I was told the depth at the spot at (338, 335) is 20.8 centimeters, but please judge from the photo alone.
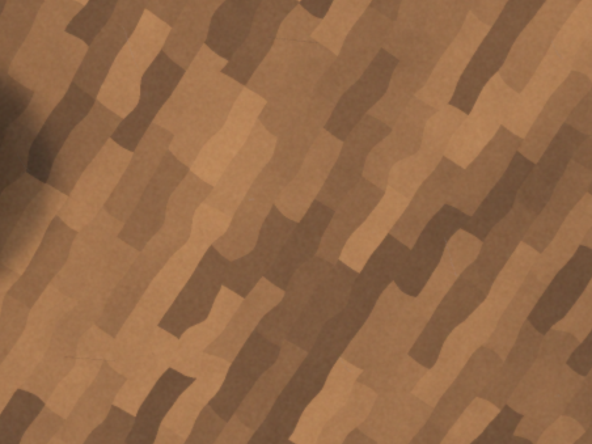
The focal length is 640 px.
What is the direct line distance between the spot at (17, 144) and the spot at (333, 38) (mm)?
152 millimeters
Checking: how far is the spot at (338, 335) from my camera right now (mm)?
310 millimeters
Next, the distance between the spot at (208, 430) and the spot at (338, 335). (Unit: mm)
78 millimeters
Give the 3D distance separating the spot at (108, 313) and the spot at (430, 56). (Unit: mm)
193 millimeters
